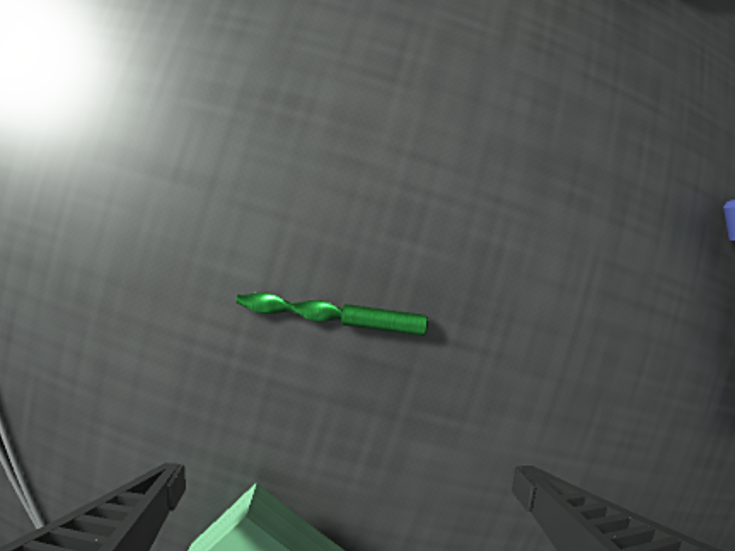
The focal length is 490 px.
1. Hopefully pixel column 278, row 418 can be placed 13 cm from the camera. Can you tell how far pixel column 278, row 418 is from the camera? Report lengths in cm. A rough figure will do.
about 17 cm
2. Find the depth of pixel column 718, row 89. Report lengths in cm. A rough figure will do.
about 18 cm
